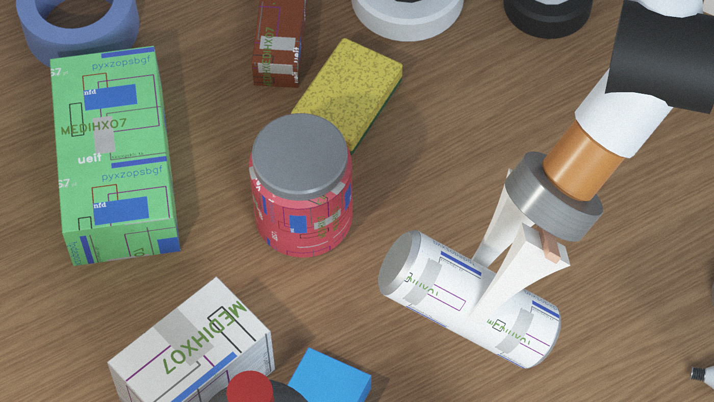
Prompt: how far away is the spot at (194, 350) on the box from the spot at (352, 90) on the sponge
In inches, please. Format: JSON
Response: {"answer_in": 12.8}

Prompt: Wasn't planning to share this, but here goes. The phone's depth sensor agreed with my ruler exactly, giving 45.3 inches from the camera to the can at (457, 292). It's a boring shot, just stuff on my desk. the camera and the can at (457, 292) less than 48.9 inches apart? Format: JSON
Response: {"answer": true}

